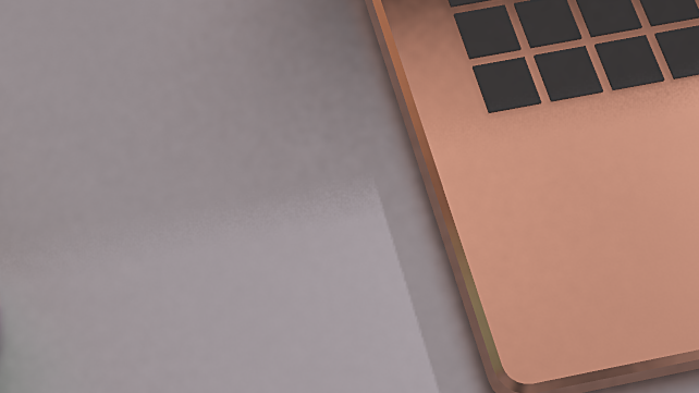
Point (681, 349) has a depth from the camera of 44 cm.
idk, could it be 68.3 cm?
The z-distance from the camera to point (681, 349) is 44 cm.
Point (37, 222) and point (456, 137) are 12.3 cm apart.
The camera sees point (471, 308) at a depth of 44.3 cm.
